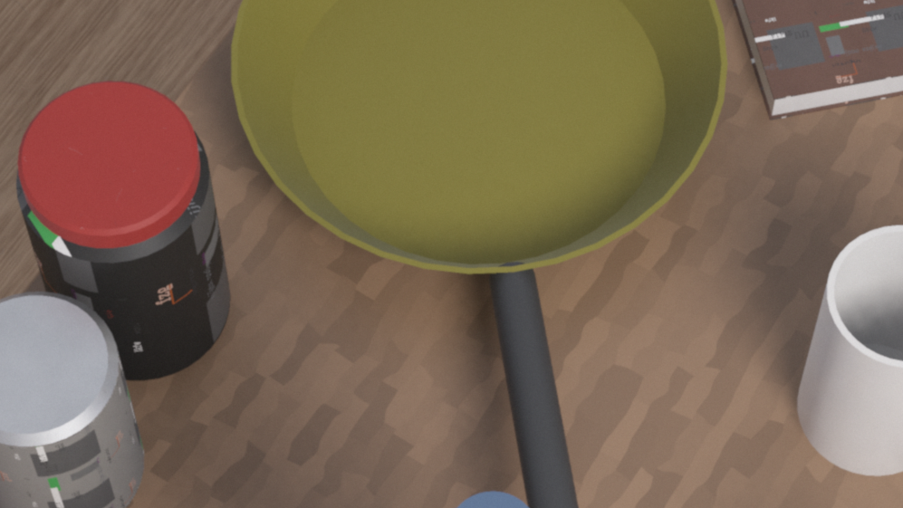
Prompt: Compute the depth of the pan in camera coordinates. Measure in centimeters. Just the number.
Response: 130.7

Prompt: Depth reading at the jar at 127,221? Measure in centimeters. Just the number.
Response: 112

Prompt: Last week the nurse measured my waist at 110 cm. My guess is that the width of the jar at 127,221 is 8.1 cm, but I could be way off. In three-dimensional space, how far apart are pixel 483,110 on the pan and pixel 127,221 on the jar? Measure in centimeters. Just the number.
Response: 24.9

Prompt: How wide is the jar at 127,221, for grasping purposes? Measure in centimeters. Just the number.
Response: 8.3

